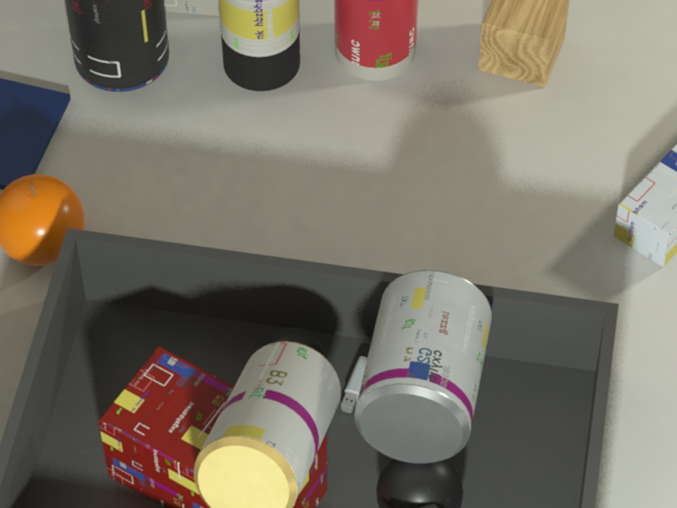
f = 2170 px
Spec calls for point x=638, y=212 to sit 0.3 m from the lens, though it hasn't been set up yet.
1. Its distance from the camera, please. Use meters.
Approximately 1.5 m
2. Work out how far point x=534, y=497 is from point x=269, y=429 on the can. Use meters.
Approximately 0.2 m
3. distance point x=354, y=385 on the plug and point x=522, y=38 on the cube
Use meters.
Approximately 0.3 m
